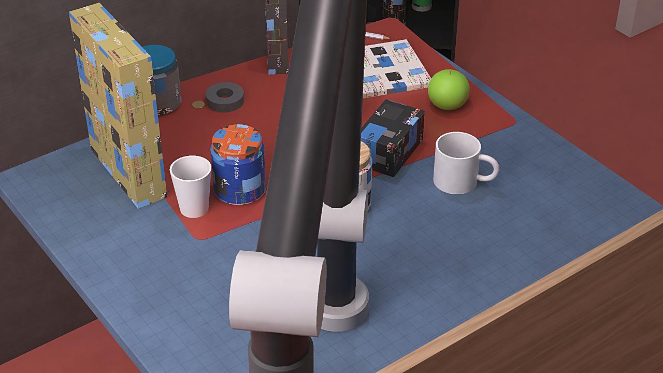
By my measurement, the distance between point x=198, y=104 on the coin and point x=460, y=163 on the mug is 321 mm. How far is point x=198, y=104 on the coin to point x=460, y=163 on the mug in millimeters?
321 mm
